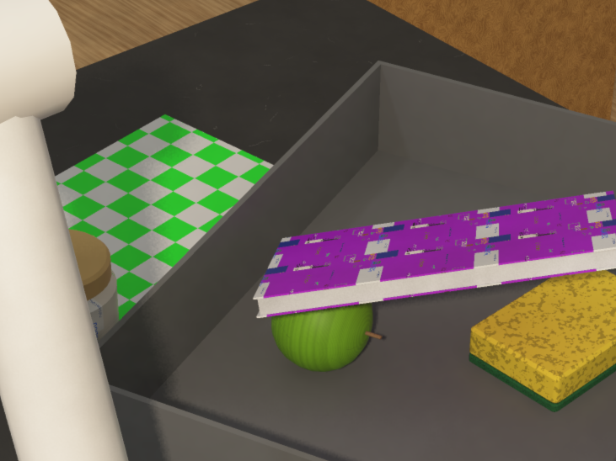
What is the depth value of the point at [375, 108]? Around 135.7 centimetres.
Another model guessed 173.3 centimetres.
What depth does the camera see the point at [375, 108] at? Around 135.7 centimetres.
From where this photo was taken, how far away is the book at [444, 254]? Around 108.4 centimetres.
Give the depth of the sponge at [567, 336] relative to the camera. Around 116 centimetres.
